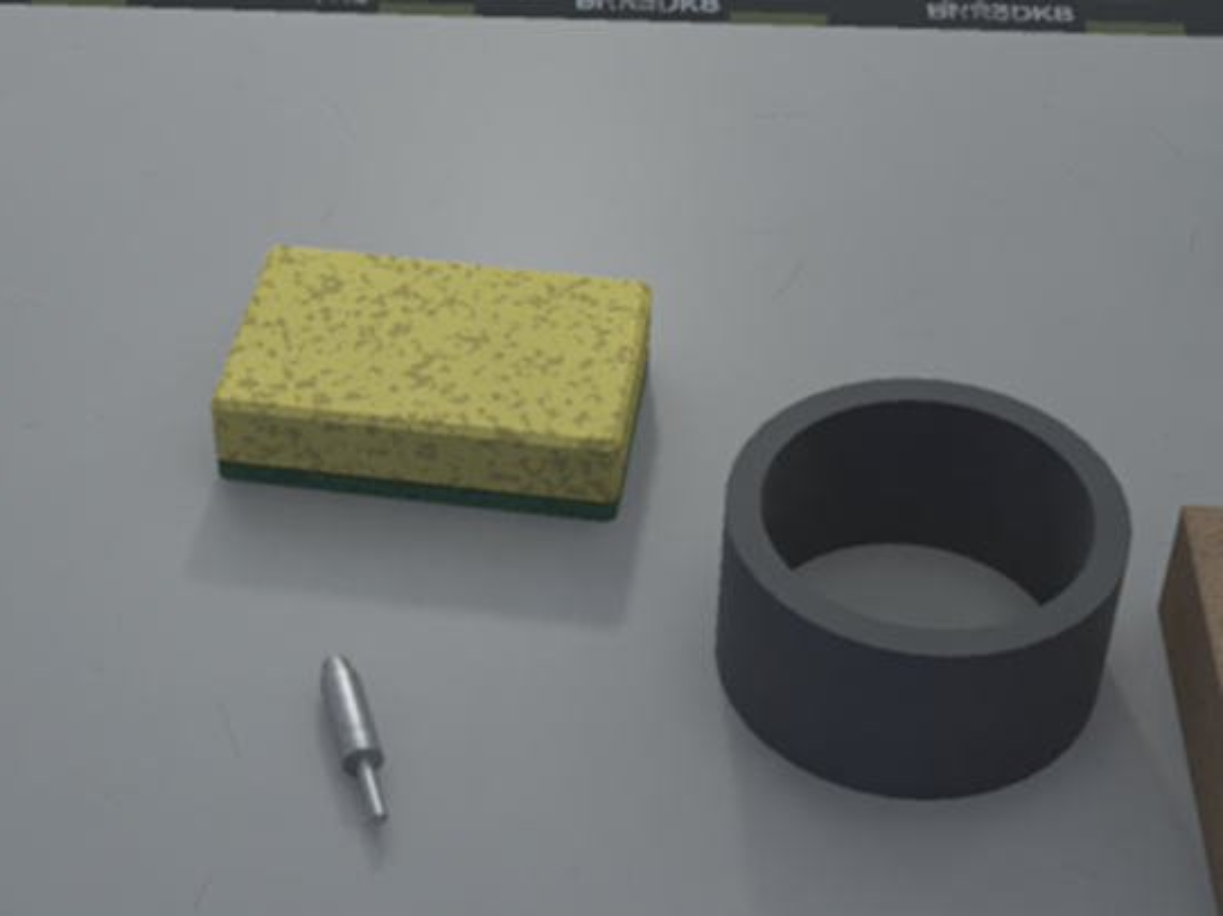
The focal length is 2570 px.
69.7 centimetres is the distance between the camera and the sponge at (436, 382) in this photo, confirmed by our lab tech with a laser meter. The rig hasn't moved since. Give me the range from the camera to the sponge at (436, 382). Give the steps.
Distance from the camera ≈ 69.7 cm (your figure)
No estimate is needed, so the answer is 69.7 cm.
